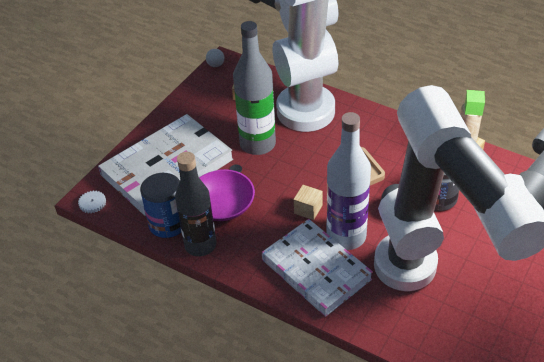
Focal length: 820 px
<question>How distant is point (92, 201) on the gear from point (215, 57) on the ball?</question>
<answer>0.46 meters</answer>
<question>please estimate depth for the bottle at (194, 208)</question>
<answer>1.42 meters</answer>
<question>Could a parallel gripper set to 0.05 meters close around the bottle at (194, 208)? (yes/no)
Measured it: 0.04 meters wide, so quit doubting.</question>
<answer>yes</answer>
